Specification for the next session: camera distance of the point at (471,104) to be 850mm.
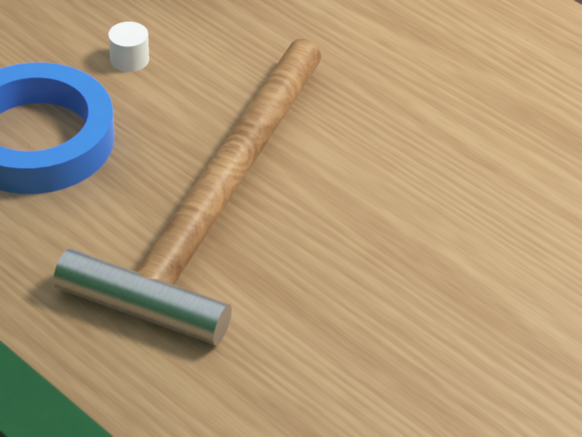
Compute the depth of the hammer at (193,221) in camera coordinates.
956mm
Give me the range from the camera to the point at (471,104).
1083mm
